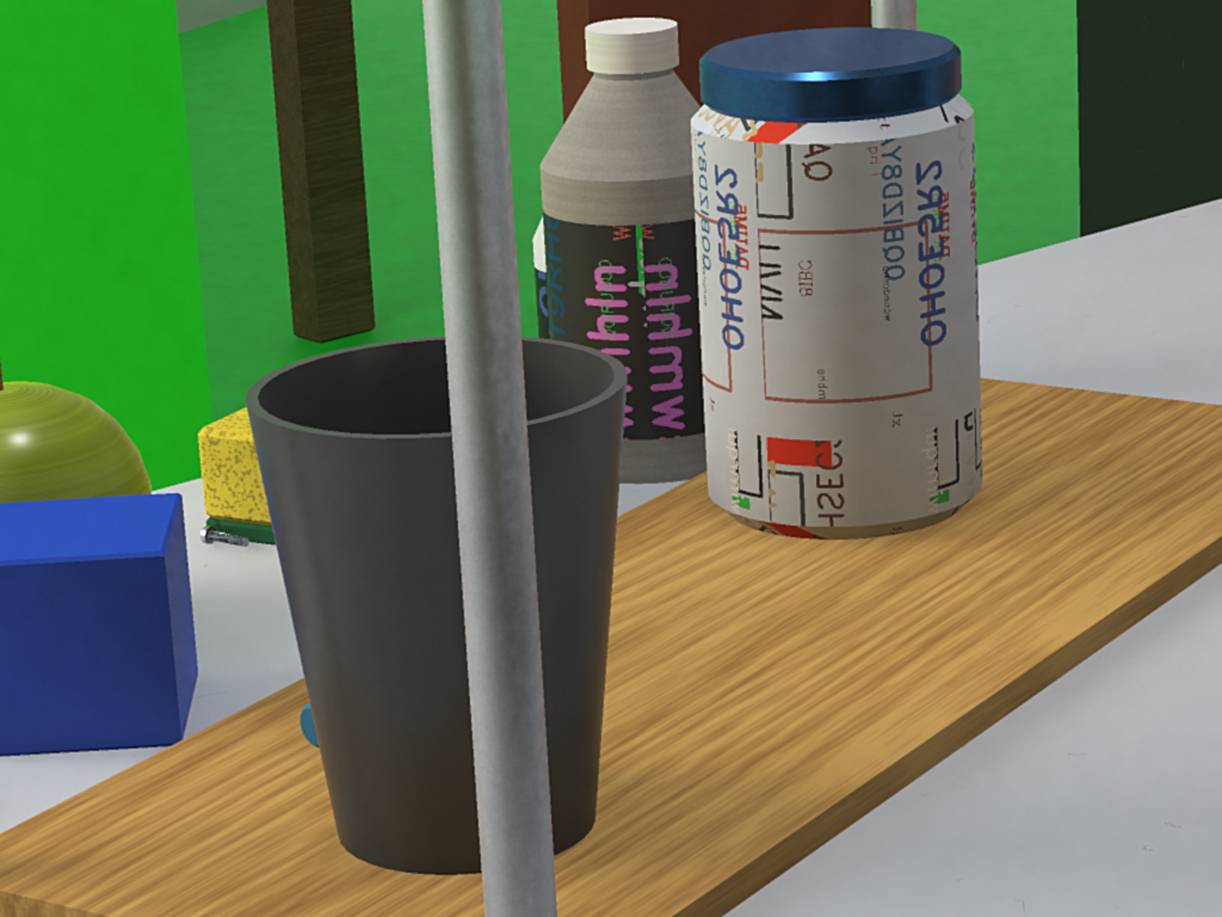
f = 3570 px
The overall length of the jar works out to 15.7cm.
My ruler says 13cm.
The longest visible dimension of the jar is 13cm.
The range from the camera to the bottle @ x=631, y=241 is 95.3cm.
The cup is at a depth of 67.7cm.
